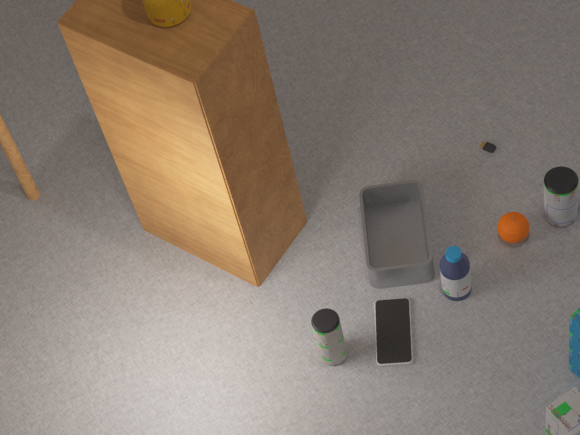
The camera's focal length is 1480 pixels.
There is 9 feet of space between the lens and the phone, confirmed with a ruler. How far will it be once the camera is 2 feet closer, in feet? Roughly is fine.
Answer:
7 feet
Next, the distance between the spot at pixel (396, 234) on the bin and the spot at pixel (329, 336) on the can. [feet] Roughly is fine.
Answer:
1 foot
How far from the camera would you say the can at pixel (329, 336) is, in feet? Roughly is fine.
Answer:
9 feet
